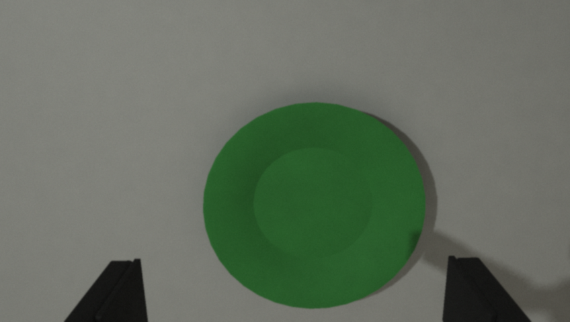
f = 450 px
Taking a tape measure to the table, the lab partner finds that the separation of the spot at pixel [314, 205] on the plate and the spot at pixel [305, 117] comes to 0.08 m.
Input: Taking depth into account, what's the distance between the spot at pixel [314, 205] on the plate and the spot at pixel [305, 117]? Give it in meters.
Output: 0.08
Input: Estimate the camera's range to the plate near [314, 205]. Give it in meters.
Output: 0.378
